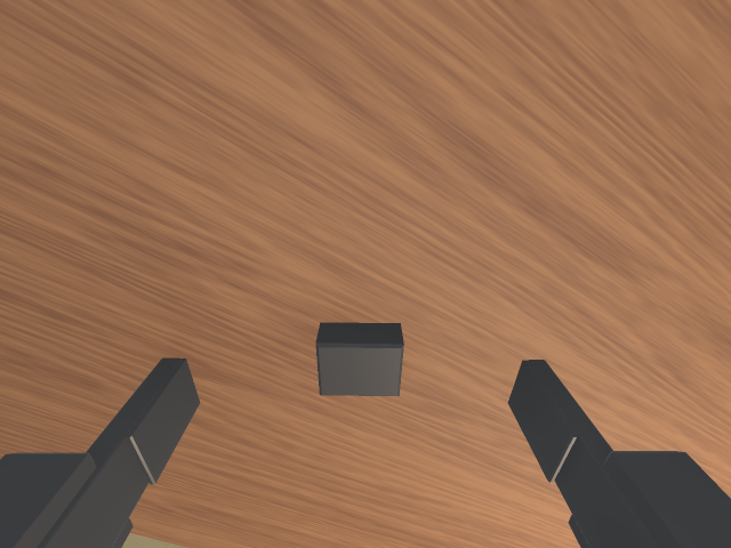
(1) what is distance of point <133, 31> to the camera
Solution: Roughly 0.067 m from the viewpoint.
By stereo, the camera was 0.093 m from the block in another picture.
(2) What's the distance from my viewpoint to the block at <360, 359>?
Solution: That's 0.093 m.
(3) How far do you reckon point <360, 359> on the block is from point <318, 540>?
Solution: It's about 0.144 m.
